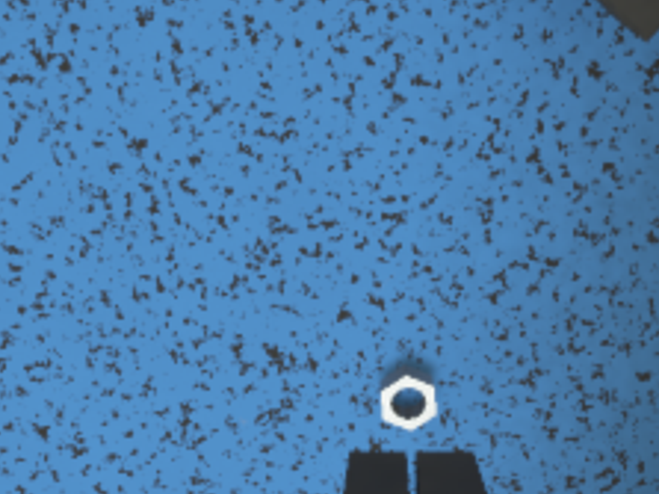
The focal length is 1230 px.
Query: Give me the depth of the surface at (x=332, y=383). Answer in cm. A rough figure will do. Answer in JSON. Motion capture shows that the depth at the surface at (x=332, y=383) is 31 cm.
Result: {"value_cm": 31}
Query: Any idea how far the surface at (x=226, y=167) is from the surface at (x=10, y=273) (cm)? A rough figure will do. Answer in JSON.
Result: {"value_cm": 6}
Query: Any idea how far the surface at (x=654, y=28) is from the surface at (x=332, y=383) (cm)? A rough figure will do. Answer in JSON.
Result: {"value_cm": 12}
